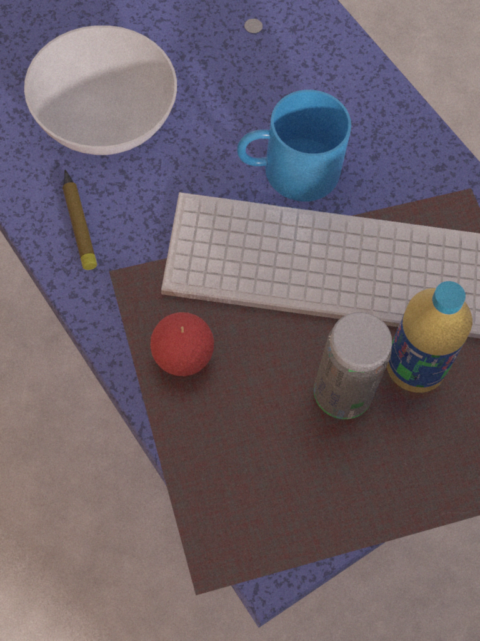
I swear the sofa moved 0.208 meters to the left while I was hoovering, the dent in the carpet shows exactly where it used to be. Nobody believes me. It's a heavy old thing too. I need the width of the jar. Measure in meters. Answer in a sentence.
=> The width across the jar works out to 0.064 meters.
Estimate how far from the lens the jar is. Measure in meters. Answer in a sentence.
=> The jar is at a depth of 1.047 meters.
